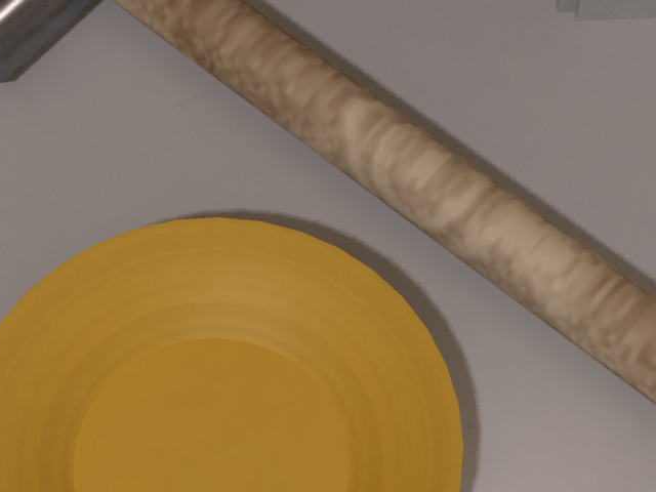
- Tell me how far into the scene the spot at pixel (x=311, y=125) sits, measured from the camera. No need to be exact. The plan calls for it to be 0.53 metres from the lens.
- 0.59 metres
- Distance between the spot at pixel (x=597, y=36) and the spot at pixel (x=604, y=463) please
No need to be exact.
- 0.15 metres
